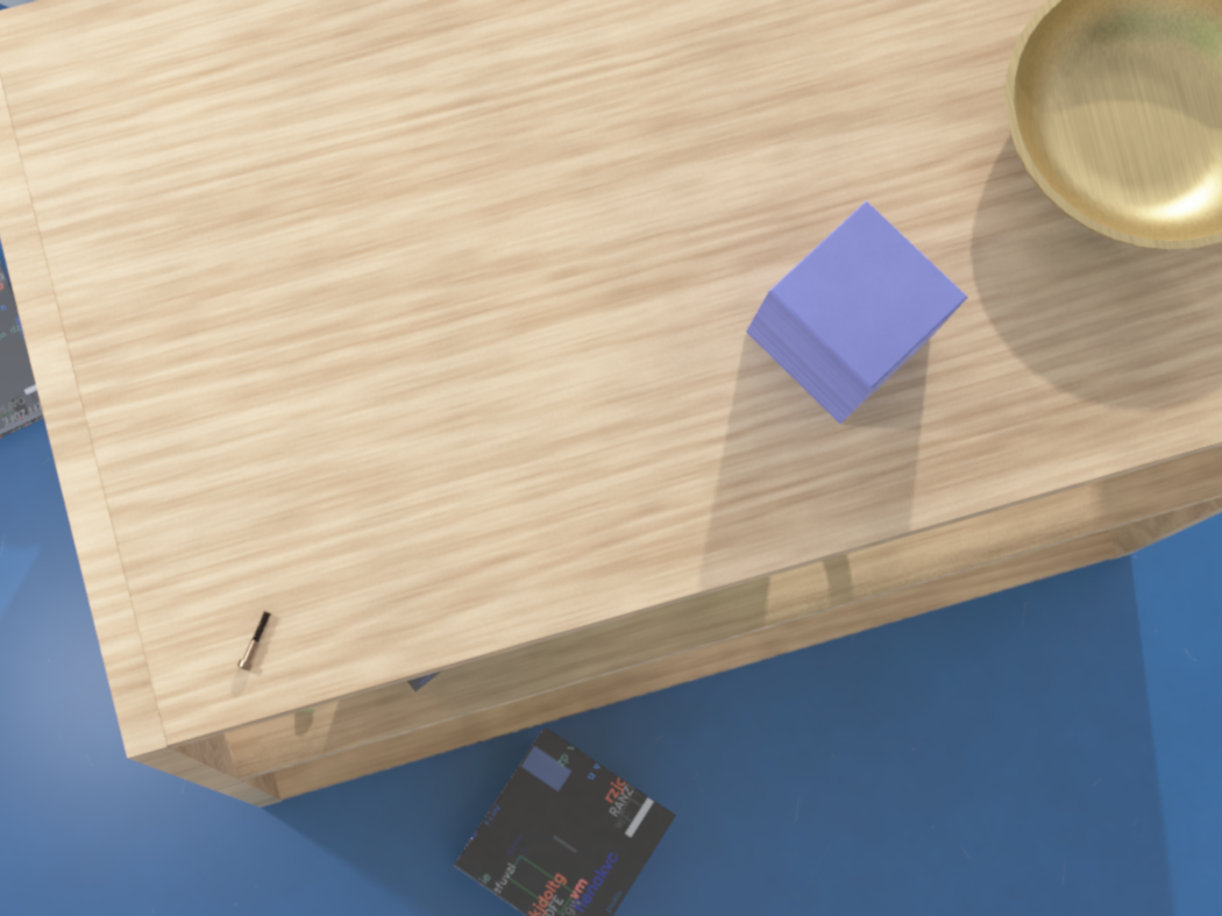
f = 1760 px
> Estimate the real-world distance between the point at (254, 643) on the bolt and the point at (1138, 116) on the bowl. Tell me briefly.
Around 14.1 inches.
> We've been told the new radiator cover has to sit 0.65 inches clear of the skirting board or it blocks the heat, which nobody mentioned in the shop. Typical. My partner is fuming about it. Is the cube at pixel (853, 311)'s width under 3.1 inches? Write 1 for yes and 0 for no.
1
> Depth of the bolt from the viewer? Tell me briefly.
It's 22.7 inches away.
